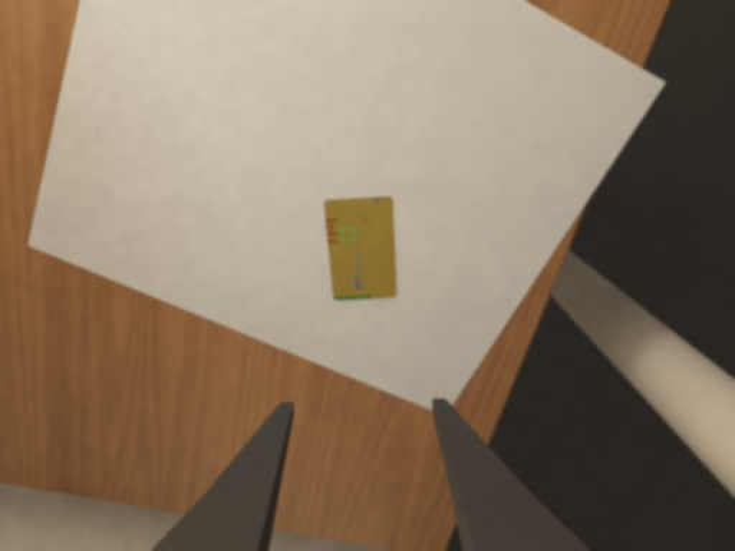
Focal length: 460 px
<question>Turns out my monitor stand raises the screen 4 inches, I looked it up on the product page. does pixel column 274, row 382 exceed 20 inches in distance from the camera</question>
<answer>no</answer>
